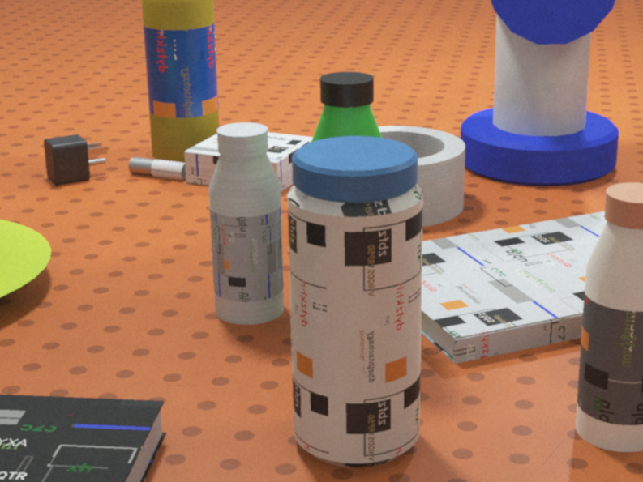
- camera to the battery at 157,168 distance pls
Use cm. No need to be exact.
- 102 cm
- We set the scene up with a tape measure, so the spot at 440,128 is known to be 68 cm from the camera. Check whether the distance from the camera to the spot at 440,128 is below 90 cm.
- yes
